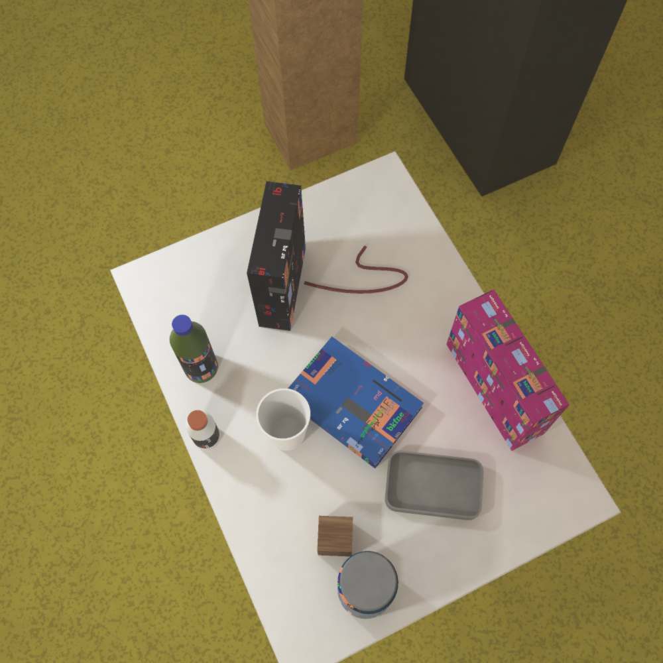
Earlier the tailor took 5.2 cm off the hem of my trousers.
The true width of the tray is 10 cm.
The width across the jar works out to 8.4 cm.
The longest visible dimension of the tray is 15.6 cm.
